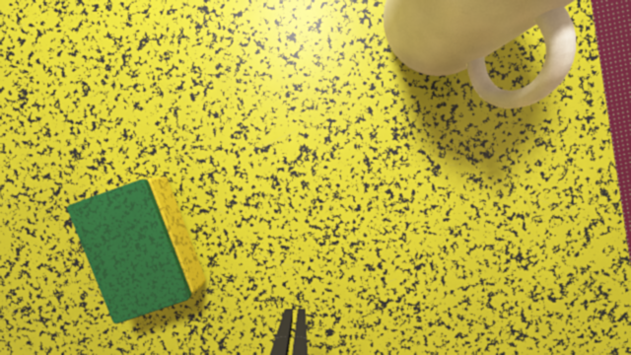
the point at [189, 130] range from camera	20.8 cm.
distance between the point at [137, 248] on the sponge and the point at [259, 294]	9.4 cm.
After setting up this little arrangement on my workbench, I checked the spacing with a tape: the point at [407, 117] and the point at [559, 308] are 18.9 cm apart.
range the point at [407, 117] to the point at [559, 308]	18.9 cm.
